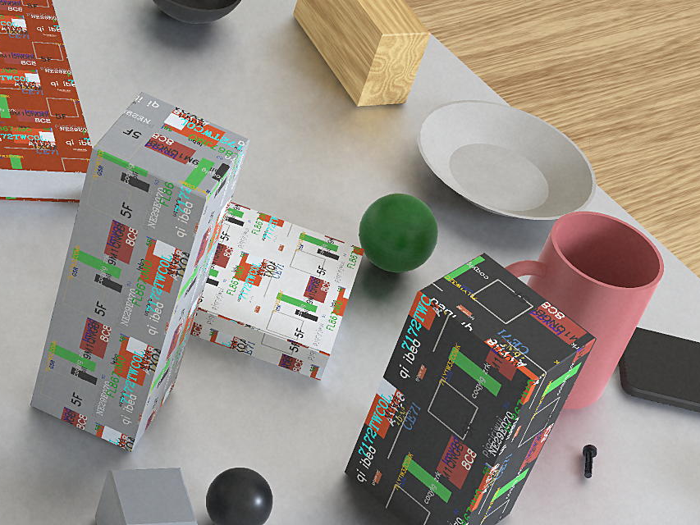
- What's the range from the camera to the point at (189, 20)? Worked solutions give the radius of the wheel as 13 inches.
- 58.9 inches
